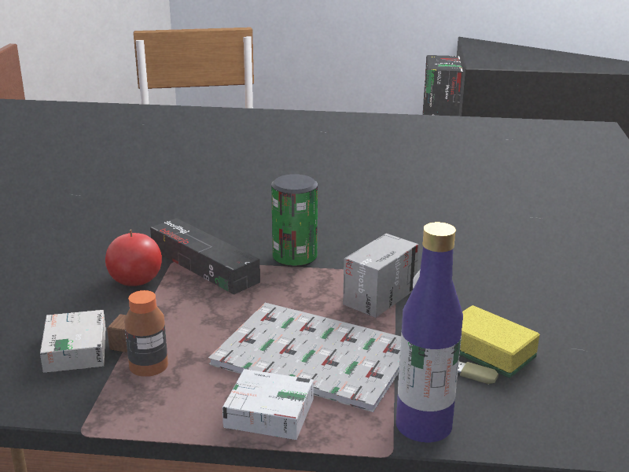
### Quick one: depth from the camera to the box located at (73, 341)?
38.3 in

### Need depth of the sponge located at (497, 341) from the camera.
38.2 in

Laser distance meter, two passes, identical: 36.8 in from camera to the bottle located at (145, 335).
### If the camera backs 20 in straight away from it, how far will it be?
56.8 in

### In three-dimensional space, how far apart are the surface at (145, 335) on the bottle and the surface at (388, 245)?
13.9 in

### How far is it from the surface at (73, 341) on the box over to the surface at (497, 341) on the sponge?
19.6 in

